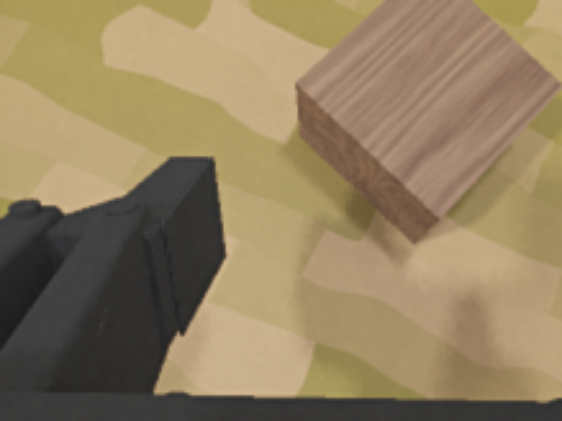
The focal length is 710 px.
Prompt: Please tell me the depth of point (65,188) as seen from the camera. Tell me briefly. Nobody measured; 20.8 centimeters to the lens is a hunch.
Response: Roughly 24.9 centimeters from the viewpoint.

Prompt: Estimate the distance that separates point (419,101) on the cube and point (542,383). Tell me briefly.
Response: Just about 10.7 centimeters.

